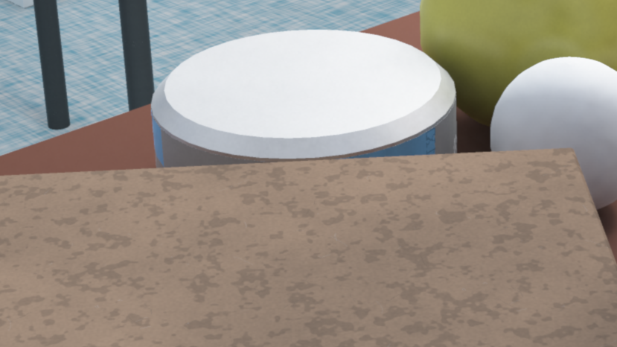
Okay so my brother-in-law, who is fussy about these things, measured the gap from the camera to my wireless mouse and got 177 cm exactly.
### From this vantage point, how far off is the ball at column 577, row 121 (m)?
Maybe 0.456 meters.

